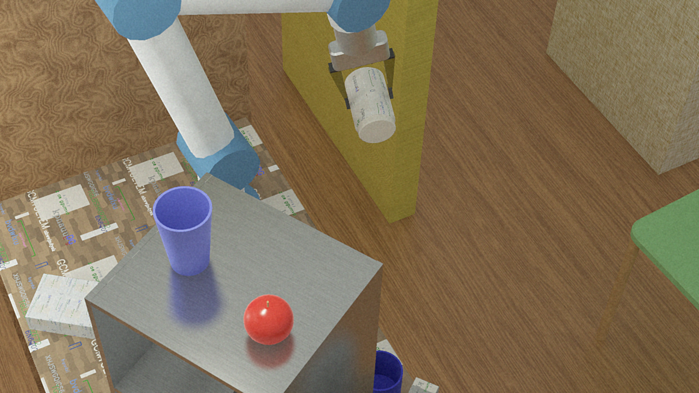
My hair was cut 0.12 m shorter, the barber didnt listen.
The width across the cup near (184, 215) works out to 0.06 m.
